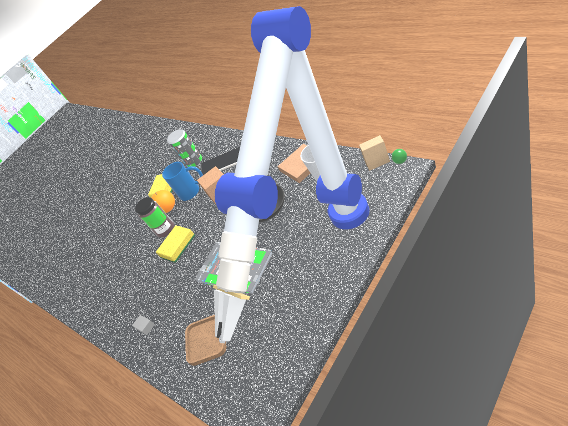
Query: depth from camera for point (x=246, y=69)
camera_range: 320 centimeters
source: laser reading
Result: 320 centimeters
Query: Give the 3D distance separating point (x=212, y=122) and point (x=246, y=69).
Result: 51 centimeters
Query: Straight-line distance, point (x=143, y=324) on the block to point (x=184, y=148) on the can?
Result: 60 centimeters
